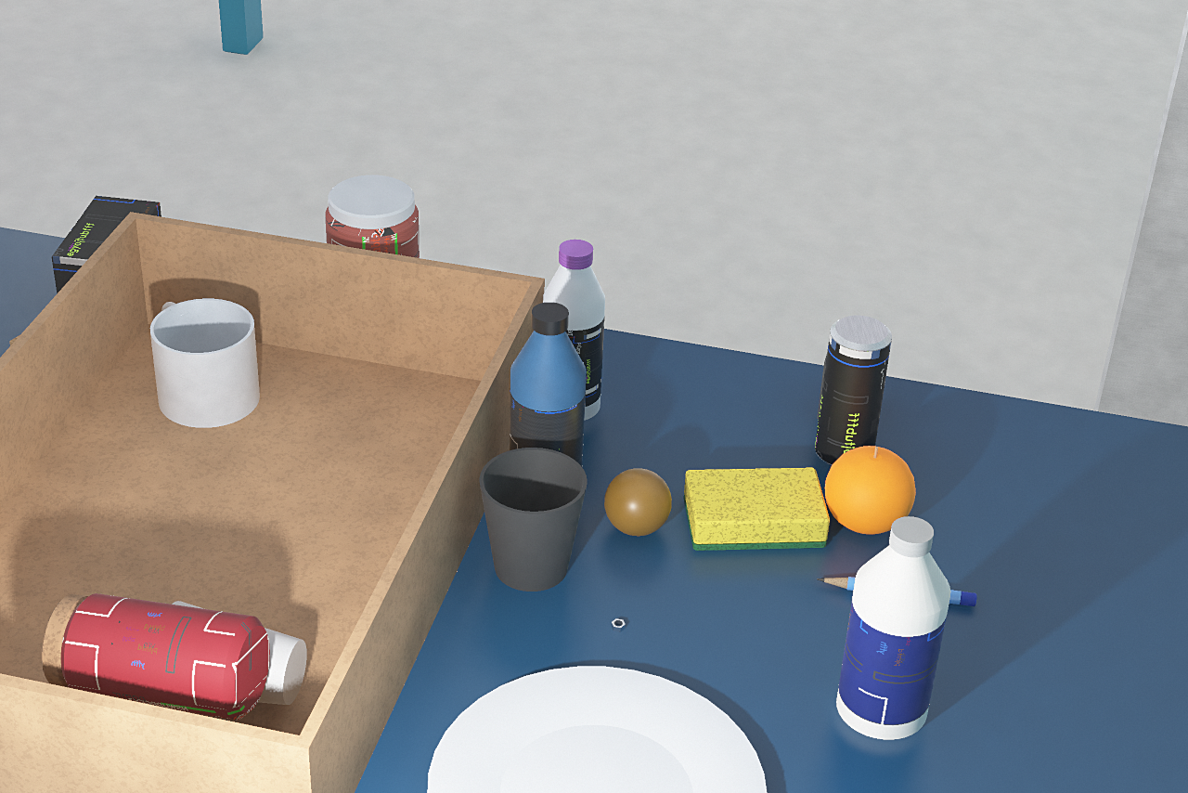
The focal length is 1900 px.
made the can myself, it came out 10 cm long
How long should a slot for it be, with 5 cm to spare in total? That comes to 15 cm.
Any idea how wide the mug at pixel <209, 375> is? 7 cm
